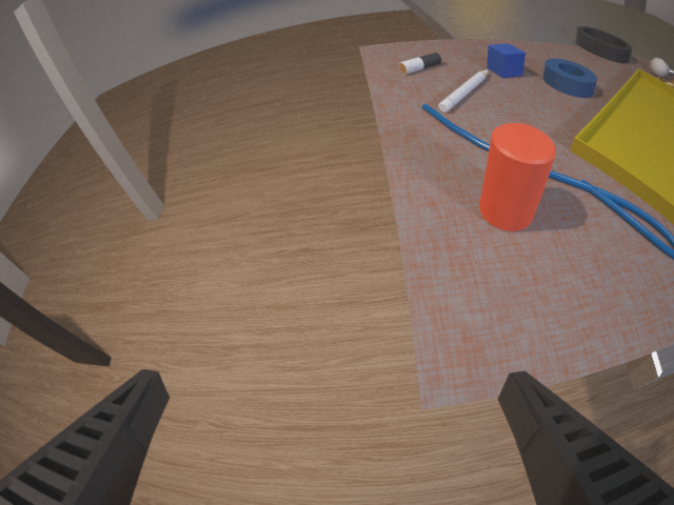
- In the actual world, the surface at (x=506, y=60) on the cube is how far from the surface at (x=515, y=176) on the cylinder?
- Straight line: 219 millimetres.
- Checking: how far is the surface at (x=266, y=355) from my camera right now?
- Roughly 1142 millimetres from the viewpoint.
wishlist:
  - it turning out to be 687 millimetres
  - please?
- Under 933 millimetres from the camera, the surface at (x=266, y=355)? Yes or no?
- No
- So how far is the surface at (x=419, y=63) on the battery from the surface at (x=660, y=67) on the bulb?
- Estimated: 393 millimetres.
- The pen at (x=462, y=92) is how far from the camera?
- The depth is 263 millimetres.
